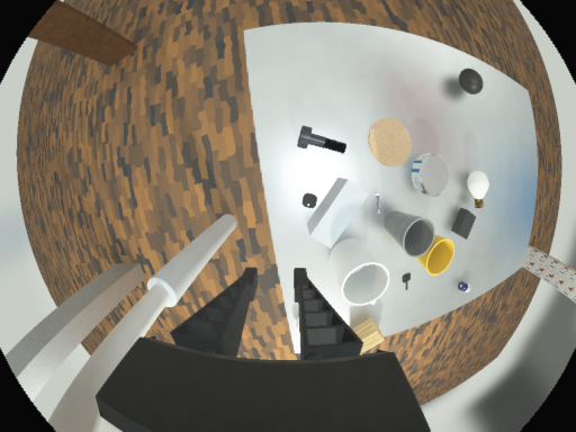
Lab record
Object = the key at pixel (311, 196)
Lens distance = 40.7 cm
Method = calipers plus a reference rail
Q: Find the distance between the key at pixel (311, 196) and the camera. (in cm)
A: 40.7
